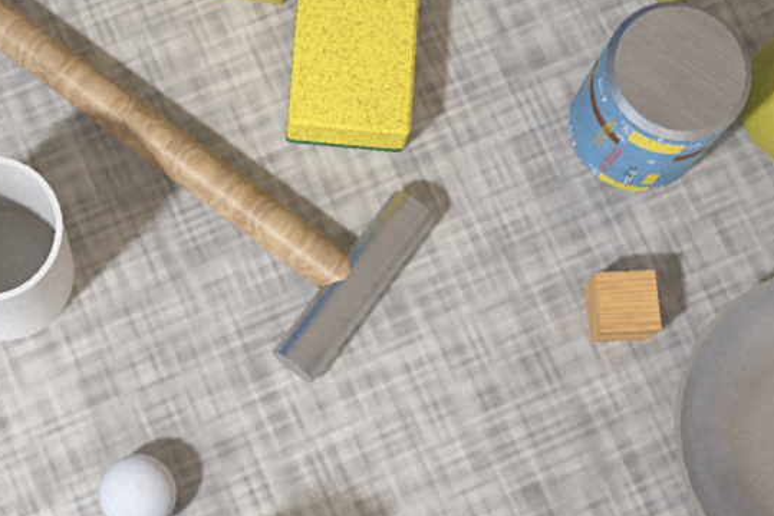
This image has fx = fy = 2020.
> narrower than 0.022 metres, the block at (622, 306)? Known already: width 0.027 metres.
nope
